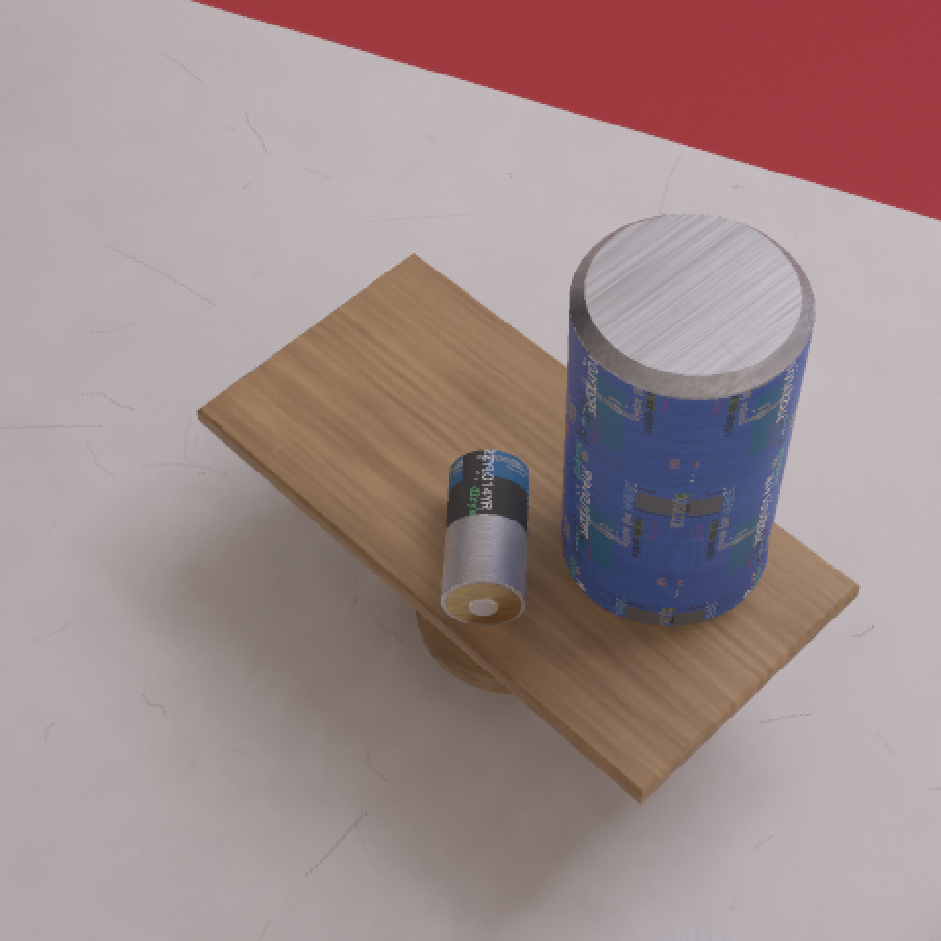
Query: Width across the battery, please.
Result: 2.5 cm
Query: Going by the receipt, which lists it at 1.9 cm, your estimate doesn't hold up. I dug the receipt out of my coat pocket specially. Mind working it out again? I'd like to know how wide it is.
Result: 1.9 cm
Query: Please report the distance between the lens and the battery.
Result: 43.1 cm
